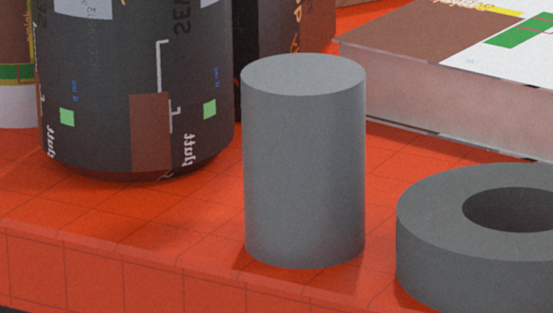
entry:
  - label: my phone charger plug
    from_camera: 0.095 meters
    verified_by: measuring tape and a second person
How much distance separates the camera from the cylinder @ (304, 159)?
0.598 meters
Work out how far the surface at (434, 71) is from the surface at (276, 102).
0.116 meters
